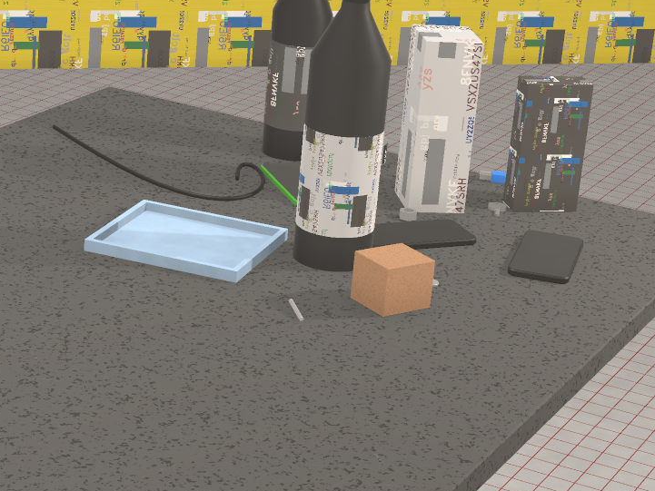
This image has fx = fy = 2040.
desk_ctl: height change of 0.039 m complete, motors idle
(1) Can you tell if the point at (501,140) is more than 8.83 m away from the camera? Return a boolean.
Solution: False
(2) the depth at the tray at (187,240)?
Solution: 2.29 m.
